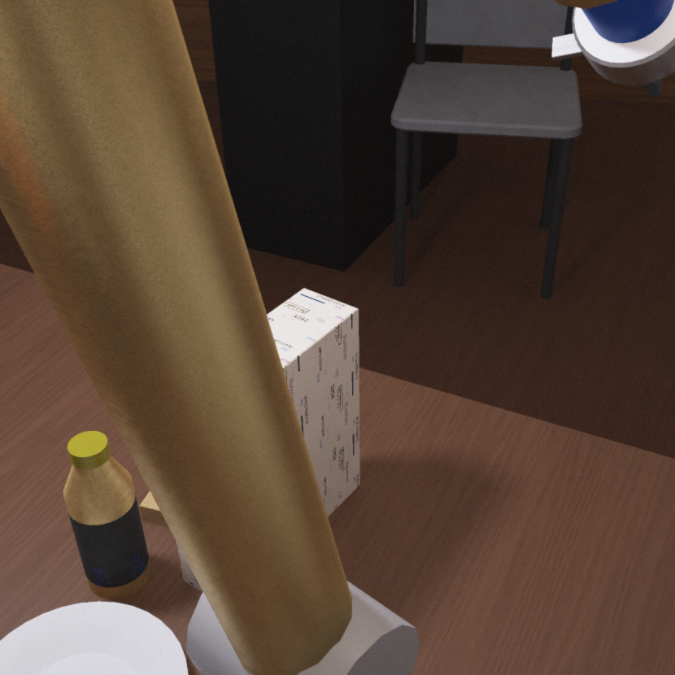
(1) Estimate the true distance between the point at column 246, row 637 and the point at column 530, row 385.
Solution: 1.593 metres
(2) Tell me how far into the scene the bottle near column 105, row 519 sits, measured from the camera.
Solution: 0.701 metres
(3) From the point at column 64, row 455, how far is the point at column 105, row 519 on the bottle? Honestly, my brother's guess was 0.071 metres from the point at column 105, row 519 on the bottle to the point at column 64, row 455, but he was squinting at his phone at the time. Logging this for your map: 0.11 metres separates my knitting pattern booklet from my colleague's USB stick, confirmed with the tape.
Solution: 0.223 metres
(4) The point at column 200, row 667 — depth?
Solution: 0.573 metres
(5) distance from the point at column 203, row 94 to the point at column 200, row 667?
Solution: 3.213 metres
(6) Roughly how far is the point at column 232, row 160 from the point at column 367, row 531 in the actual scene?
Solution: 1.739 metres
